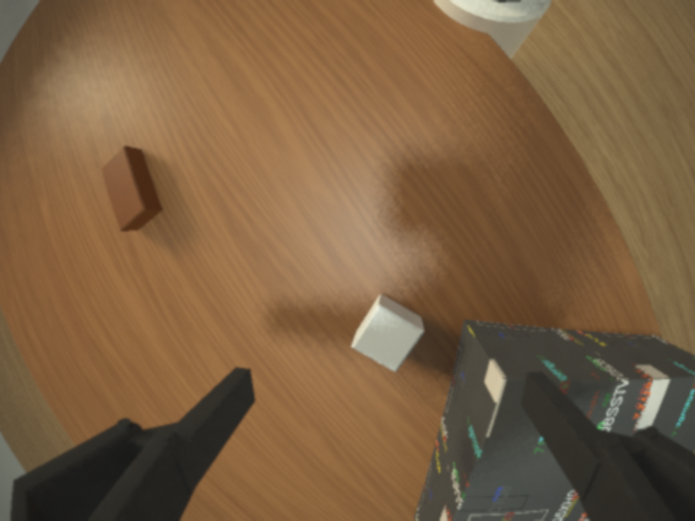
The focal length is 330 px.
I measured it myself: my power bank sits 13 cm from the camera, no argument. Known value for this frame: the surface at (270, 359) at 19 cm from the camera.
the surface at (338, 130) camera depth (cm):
17
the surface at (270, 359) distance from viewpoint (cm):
19
